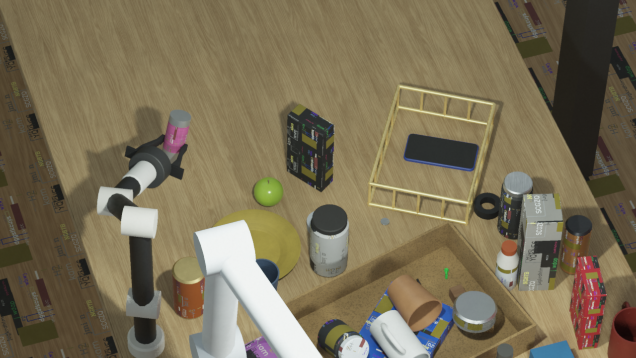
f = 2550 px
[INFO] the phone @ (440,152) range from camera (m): 5.25
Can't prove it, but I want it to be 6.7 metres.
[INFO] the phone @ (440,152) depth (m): 5.25
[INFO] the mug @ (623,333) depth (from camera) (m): 4.96
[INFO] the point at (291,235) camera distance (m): 5.1
